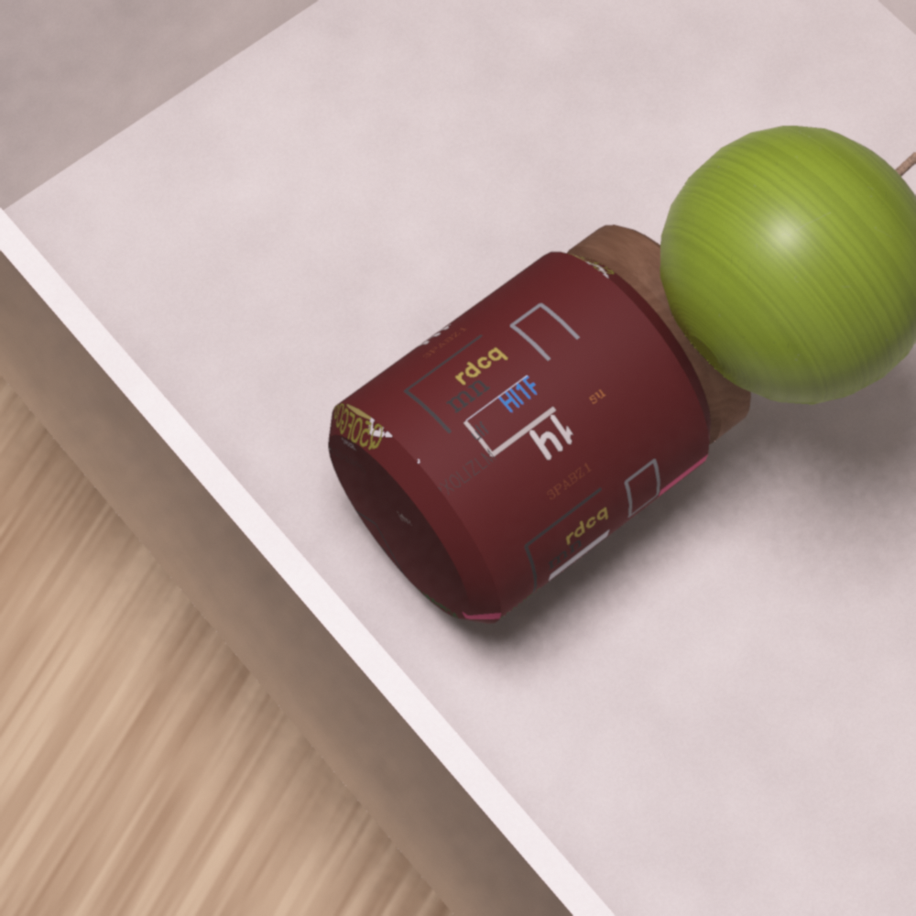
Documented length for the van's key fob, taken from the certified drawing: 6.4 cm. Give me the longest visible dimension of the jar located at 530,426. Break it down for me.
Distance from the camera: about 69.7 cm
Edge pixels: (376, 542), (677, 324)
Span in the image = sqrt((677 - 376)^2 + (542 - 324)^2) = 372 px
Focal length: about 2530 px
Actual span = distance from the camera * span in the image / focal length = 69.7 * 372 / 2530 = 10.2 cm
